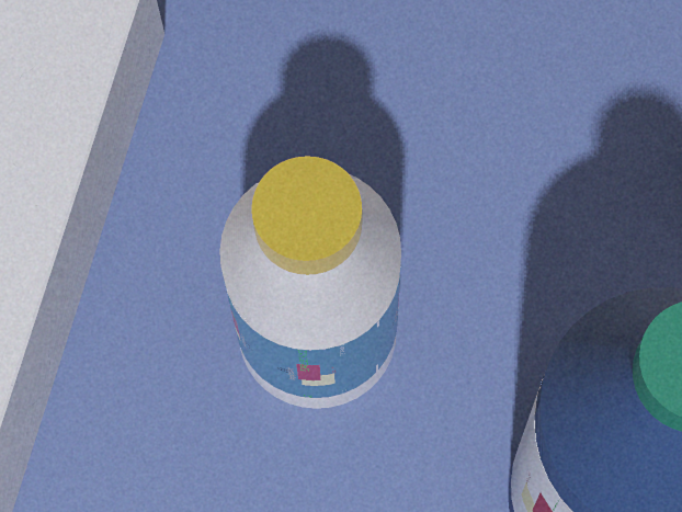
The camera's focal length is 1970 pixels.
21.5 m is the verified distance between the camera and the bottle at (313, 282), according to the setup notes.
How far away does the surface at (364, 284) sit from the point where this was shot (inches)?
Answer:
It's about 21.9 in away.
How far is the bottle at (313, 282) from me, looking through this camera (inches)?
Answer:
It looks closer to 21.5 in, so I'd double-check that 21.5 m.
